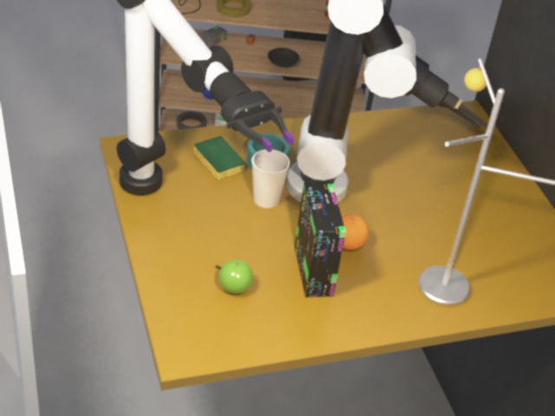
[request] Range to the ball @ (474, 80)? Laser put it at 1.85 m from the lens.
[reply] 1.85 m
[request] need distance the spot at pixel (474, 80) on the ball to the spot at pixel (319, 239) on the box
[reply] around 0.42 m
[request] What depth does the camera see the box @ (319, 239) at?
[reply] around 1.96 m
